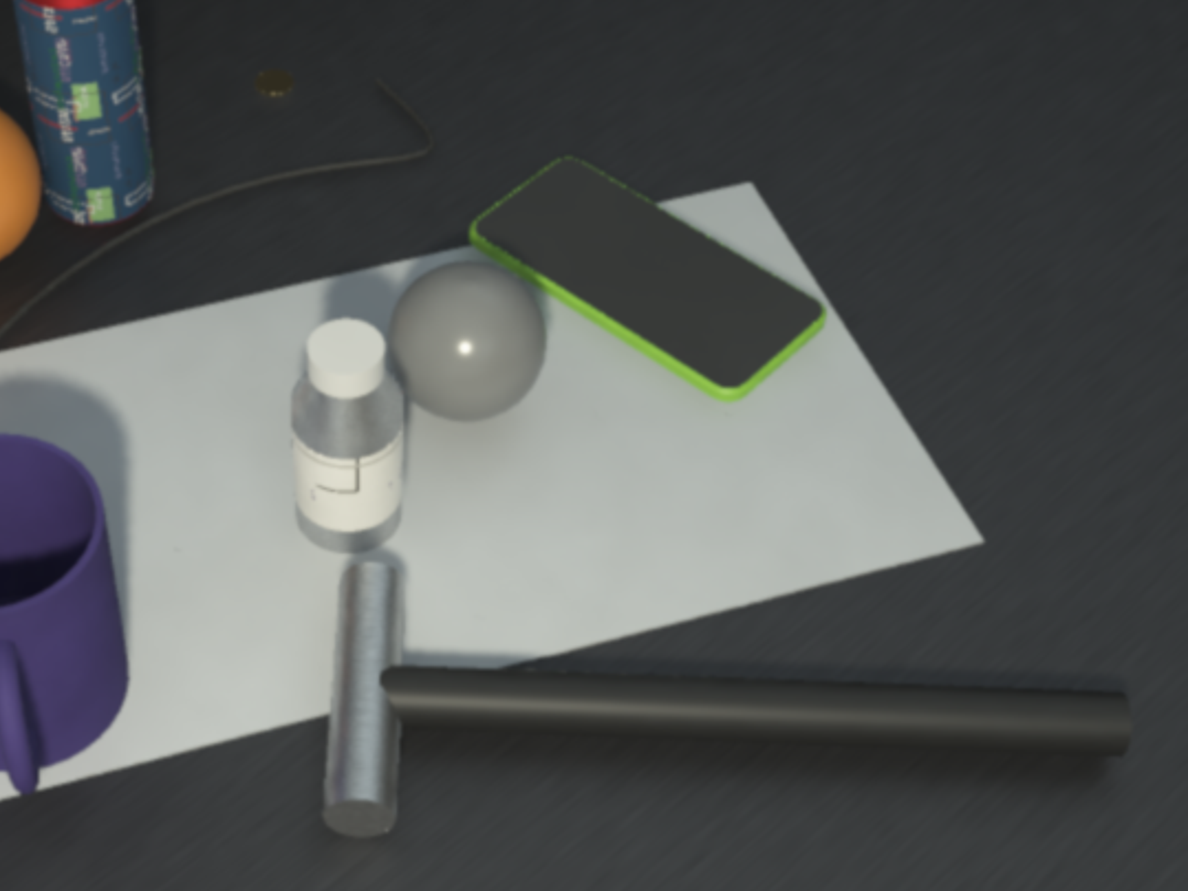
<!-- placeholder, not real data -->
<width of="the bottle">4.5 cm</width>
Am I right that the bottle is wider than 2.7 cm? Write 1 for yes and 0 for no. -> 1
